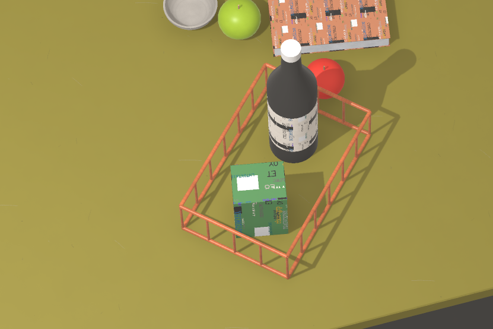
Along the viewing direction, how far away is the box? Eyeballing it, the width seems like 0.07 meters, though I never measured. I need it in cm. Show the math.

Real size ≈ 8.0 cm
Edge pixels: (233, 201), (286, 197)
Size in the image = √((286 - 233)² + (201 - 197)²) = 53 px
Focal length ≈ 2730 px
Distance = focal length · real size / size in the image = 2730 · 8.0 / 53 = 412.1 cm
